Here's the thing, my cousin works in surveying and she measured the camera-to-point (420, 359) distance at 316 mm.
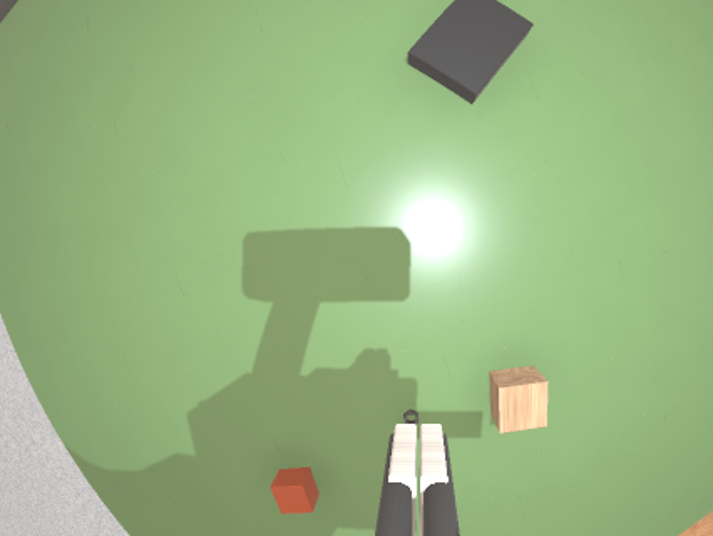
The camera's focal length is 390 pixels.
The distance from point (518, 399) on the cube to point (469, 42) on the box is 287 mm.
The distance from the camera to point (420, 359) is 316 mm.
